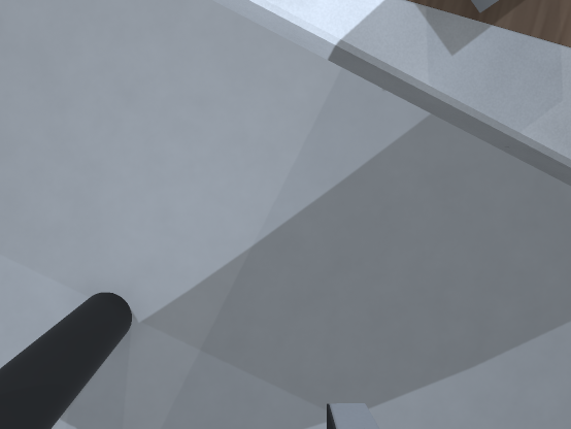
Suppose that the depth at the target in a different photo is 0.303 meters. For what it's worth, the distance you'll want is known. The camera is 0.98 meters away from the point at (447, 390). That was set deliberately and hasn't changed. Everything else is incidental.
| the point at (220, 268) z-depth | 0.941 meters |
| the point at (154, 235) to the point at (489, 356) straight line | 0.629 meters |
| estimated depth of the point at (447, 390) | 0.98 meters |
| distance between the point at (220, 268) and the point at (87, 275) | 0.23 meters |
